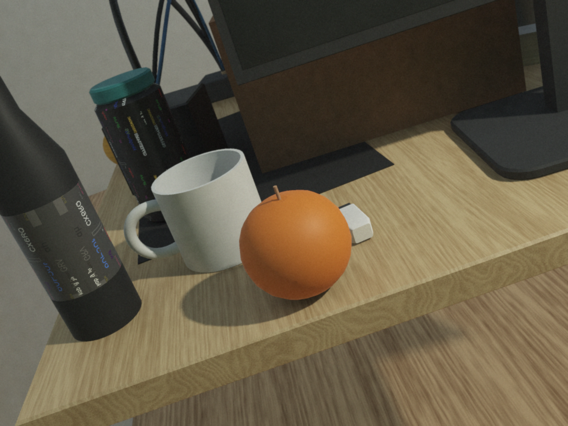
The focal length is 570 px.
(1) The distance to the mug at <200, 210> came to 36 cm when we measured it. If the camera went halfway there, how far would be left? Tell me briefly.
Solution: It works out to 18 cm.
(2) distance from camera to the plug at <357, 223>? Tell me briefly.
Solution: It's 35 cm away.
